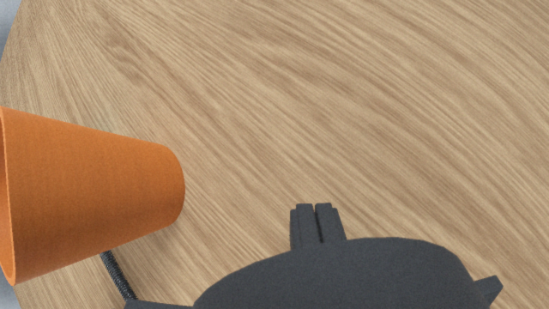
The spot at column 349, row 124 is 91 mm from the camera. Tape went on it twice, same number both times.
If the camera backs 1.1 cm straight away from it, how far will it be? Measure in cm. 10.2
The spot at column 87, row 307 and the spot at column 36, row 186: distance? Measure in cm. 18.7
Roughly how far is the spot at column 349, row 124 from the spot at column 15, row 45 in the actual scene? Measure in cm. 57.8
